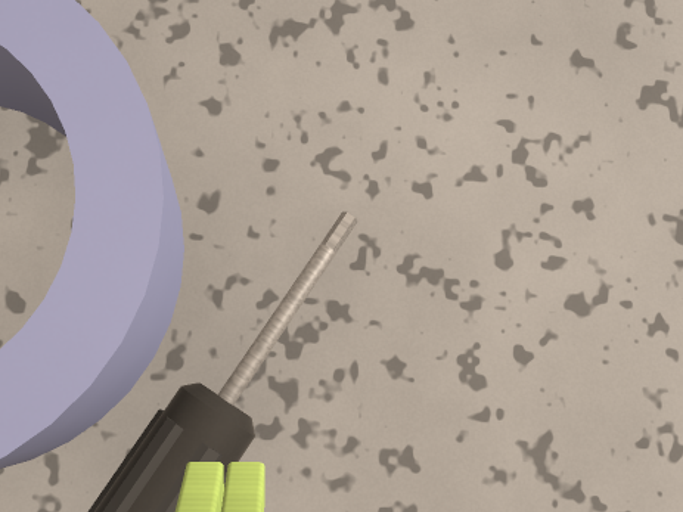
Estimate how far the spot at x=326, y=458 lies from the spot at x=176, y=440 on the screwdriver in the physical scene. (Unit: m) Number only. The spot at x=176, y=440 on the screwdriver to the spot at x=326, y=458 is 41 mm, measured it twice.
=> 0.041
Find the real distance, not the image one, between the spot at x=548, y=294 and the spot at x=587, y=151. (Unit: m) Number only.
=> 0.041
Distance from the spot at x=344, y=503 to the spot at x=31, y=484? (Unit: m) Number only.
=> 0.075
